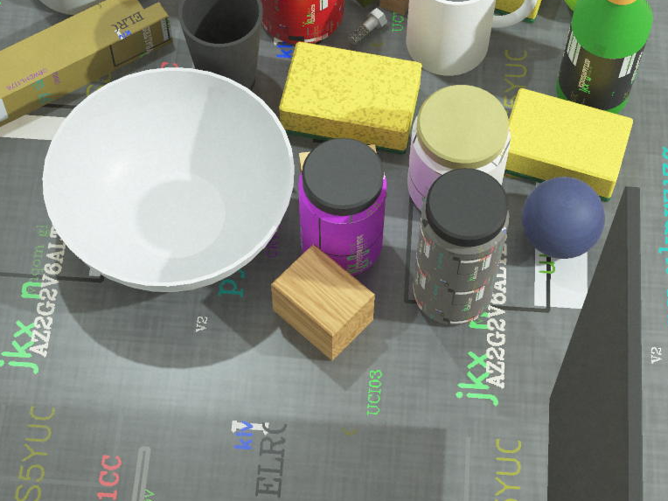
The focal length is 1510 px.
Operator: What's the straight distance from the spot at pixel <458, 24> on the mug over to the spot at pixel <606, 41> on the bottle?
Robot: 125mm
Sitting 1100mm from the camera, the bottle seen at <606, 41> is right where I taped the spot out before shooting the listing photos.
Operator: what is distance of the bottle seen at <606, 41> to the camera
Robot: 1100mm
